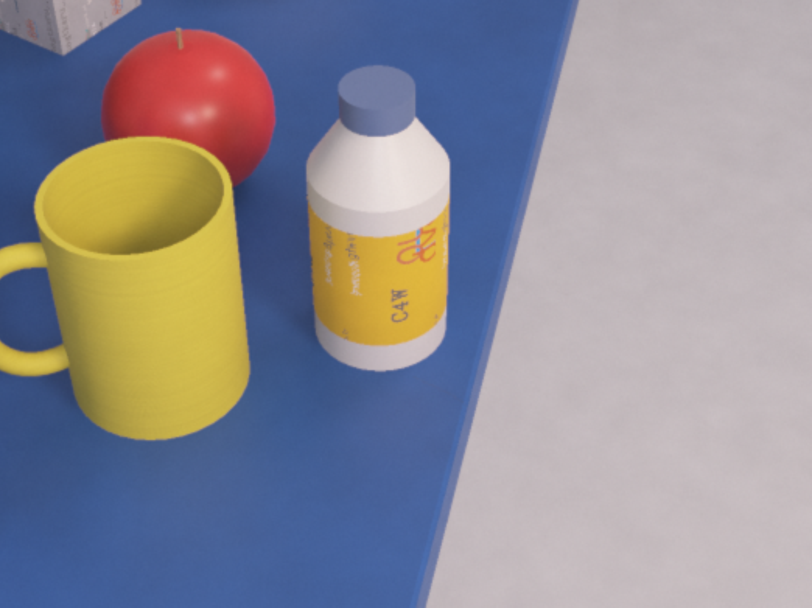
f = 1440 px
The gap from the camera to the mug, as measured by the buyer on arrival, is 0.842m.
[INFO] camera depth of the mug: 0.842m
